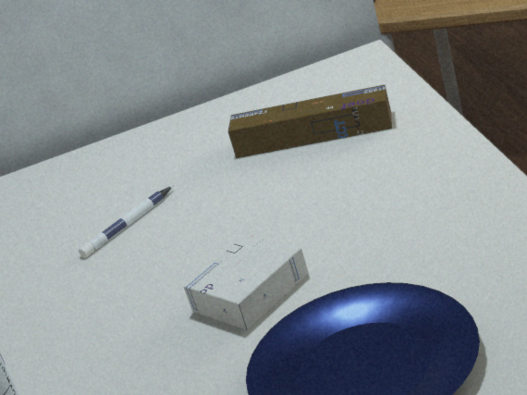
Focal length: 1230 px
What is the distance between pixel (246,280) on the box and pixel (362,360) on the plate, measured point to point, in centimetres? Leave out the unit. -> 16
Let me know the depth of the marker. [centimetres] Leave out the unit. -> 140
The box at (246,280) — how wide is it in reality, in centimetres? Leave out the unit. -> 11
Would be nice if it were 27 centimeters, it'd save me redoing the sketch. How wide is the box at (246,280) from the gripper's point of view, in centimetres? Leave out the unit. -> 11
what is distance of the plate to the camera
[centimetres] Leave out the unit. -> 110
